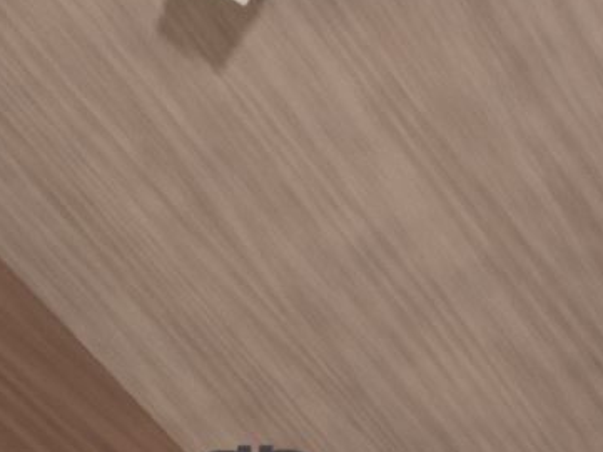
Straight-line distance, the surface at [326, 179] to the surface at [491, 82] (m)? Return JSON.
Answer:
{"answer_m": 0.064}
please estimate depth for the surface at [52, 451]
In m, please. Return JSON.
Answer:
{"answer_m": 0.436}
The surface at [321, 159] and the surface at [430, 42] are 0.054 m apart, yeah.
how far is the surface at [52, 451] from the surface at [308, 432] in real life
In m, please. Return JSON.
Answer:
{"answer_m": 0.103}
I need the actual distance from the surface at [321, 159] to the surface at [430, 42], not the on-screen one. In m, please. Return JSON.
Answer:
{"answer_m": 0.054}
